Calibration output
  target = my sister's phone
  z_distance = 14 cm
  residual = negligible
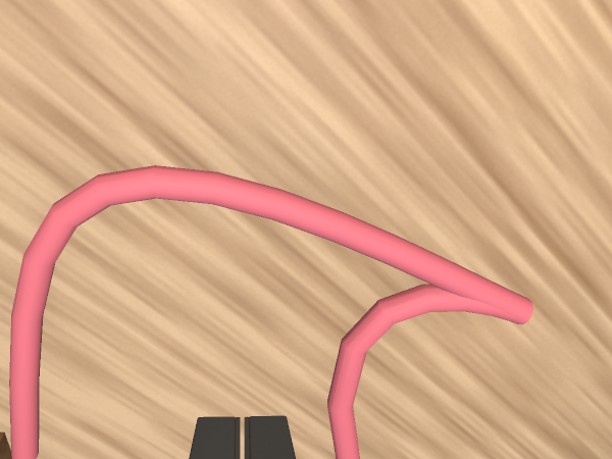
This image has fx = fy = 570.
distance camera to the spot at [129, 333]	13.4 cm
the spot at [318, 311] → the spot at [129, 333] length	4.6 cm
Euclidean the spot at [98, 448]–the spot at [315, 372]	6.3 cm
